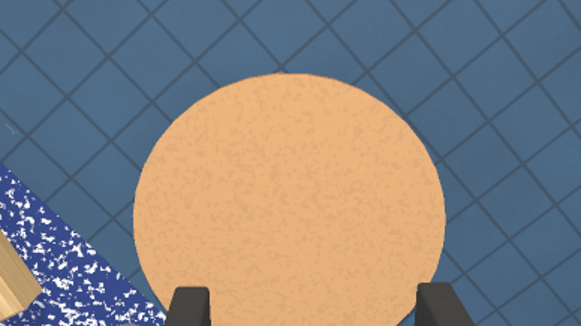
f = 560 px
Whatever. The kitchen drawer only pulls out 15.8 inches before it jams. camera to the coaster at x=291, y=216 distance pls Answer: 7 inches
